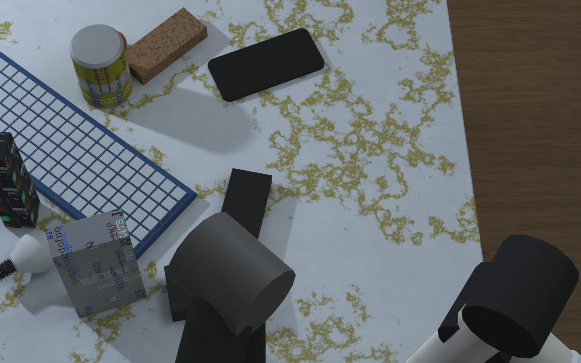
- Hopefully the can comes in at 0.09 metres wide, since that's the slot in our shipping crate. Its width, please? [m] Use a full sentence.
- The can has a width of 0.07 metres.
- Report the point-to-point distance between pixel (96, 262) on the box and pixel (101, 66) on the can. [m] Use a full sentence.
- Pixel (96, 262) on the box and pixel (101, 66) on the can are 0.31 metres apart.
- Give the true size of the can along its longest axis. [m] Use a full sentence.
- Along its longest axis, the can measures 0.12 metres.
